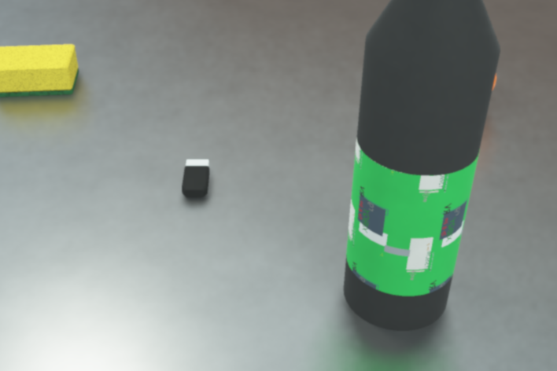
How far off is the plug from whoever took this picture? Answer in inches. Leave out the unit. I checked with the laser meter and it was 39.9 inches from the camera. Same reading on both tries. 39.9
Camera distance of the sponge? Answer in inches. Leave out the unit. 47.6
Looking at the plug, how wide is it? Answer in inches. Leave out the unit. 1.4
